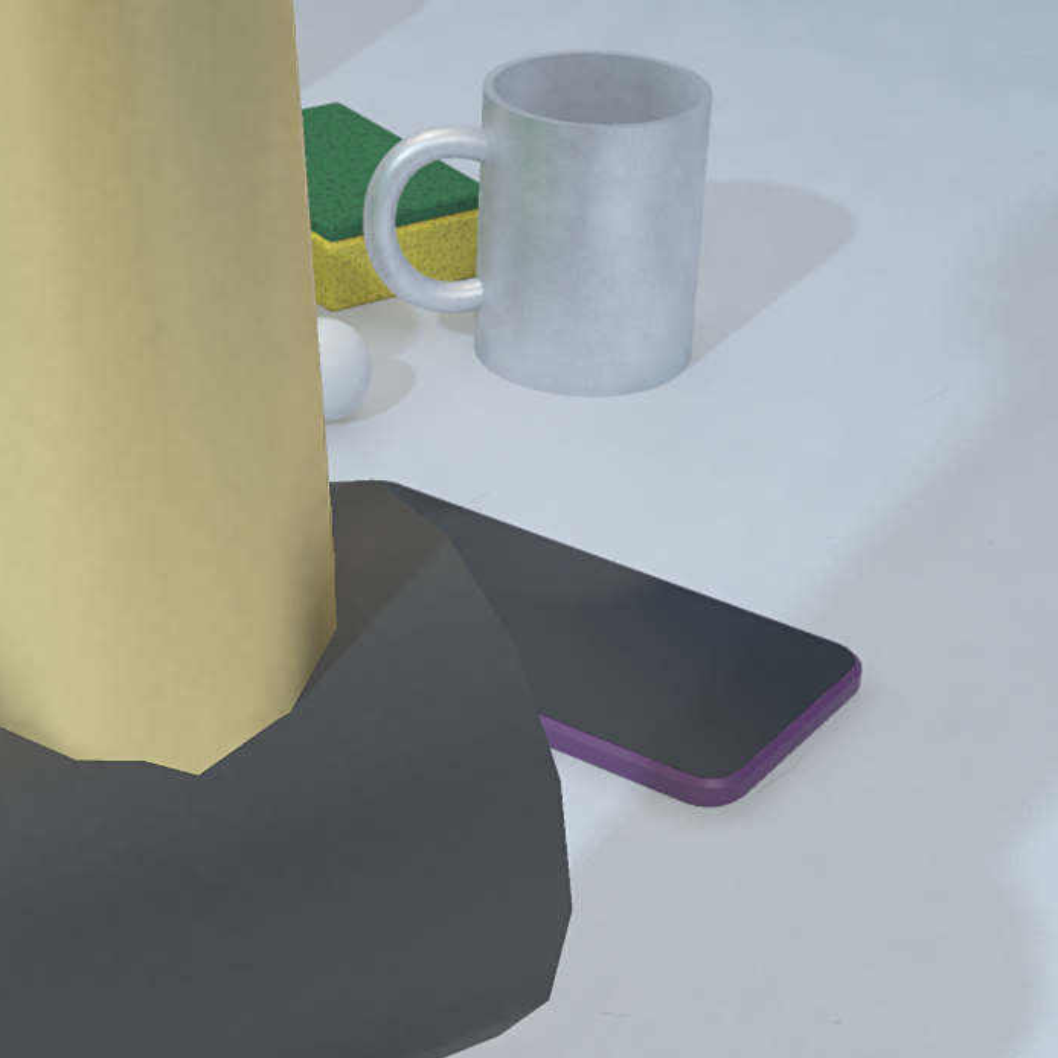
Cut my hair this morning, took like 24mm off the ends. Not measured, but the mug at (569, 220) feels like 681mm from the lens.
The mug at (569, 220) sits 762mm from the camera.
